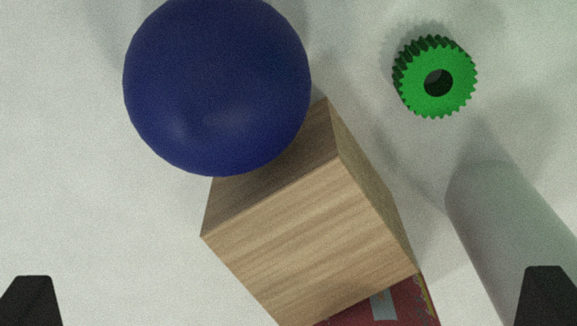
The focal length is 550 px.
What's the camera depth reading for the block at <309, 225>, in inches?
6.7 in
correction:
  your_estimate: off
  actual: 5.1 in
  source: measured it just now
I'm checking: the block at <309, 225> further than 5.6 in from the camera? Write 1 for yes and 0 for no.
0
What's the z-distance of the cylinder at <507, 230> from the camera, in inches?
5.4 in
